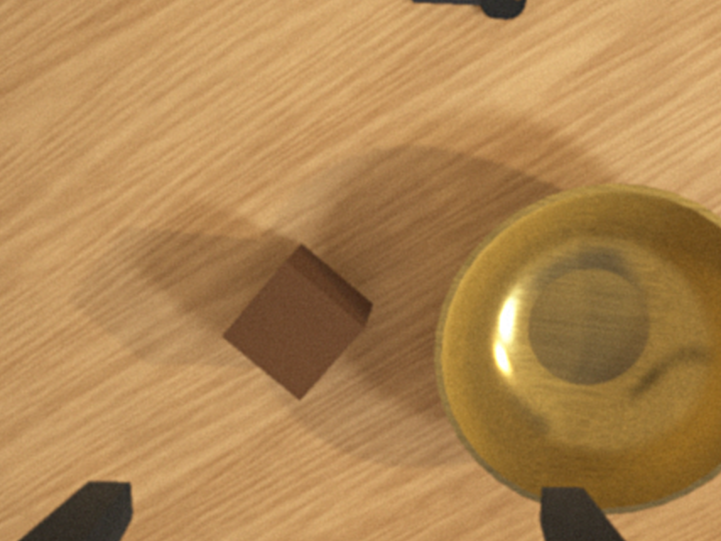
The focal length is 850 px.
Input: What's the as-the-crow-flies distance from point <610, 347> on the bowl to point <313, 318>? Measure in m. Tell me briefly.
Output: Looks like 0.137 m.
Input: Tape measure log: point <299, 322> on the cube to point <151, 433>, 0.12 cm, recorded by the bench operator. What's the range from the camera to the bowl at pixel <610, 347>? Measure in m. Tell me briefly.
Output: Approximately 0.383 m.
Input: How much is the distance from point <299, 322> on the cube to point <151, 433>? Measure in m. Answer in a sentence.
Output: That 0.12 cm doesn't fit this picture. I'd estimate 0.115 m.
